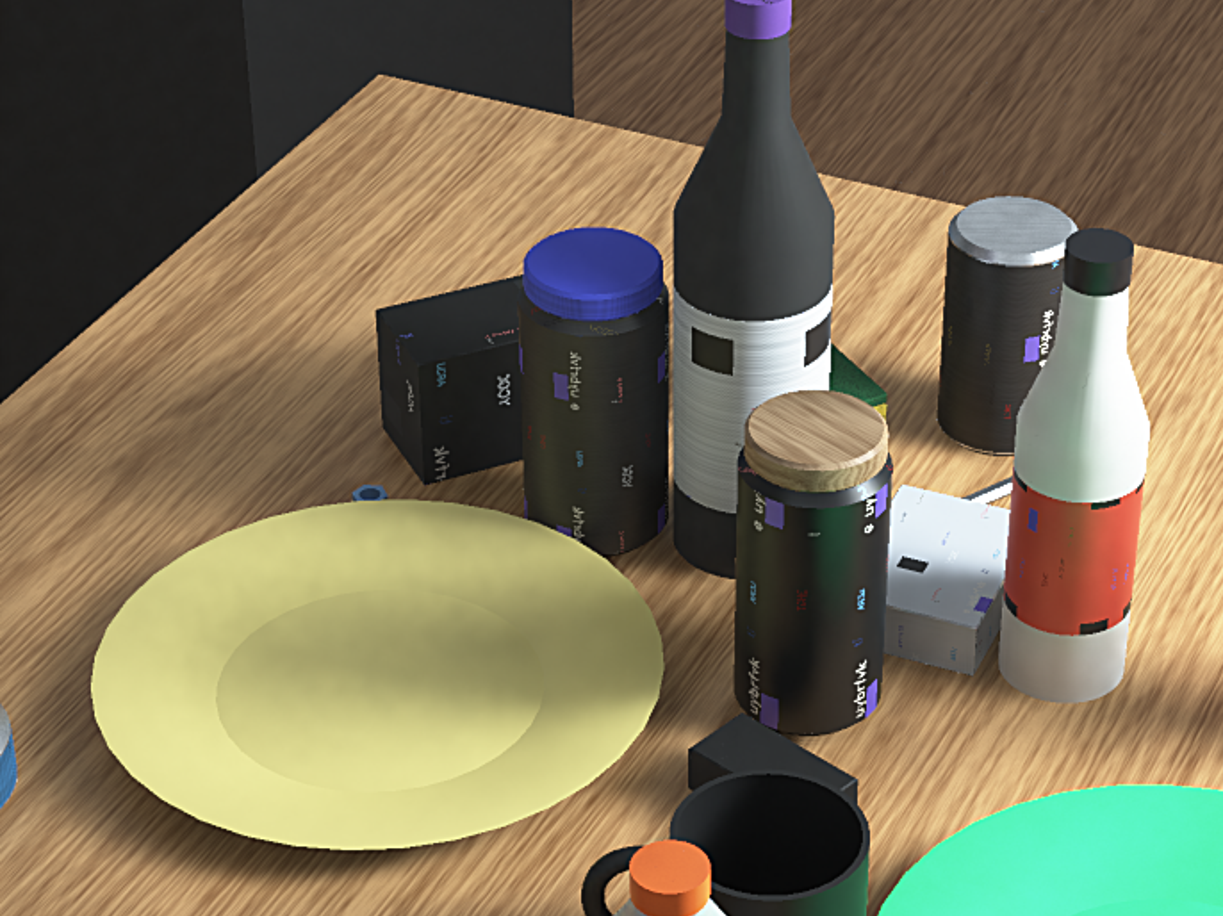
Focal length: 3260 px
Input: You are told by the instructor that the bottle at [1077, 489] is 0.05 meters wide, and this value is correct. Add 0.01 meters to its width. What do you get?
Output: 0.06 meters
